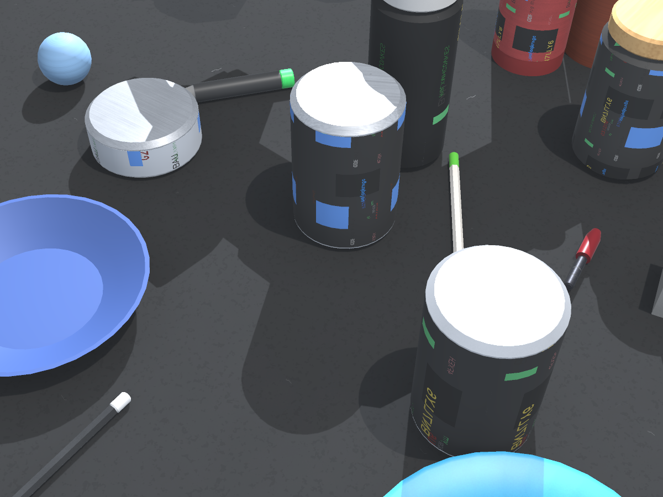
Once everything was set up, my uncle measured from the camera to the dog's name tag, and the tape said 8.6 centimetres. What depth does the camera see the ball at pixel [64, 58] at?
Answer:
70.4 centimetres
